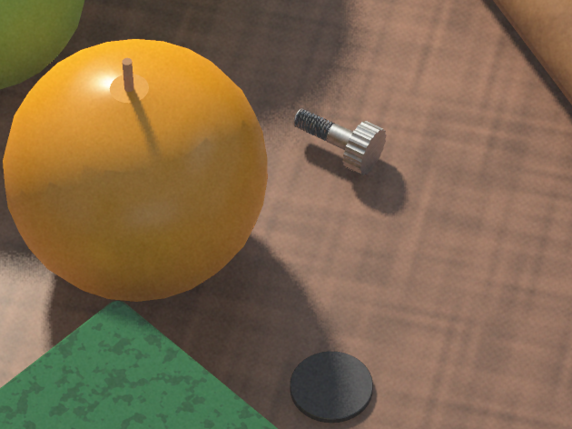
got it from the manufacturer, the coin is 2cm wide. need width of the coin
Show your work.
True size ≈ 2.0 cm (from the question)
So the width is 2.0 cm.
